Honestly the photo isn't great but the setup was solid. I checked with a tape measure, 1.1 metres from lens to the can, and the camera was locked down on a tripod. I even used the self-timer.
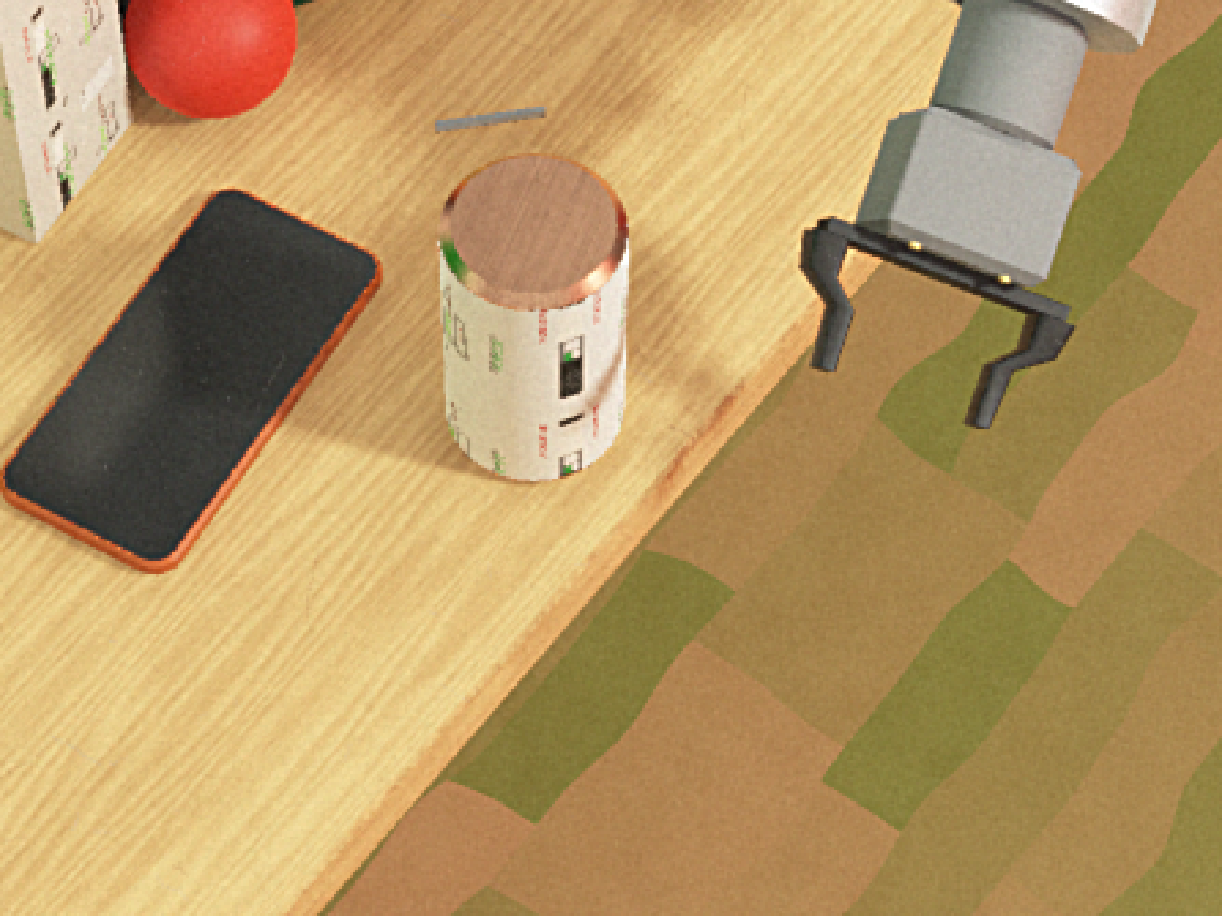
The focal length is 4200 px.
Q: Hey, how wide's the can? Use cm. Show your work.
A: Depth = 110.0 cm (given)
Opposite edges: (444, 317), (624, 317)
Apparent size = 624 - 444 = 180 px
True size = depth * apparent size / focal length = 110.0 * 180 / 4200 = 4.7 cm
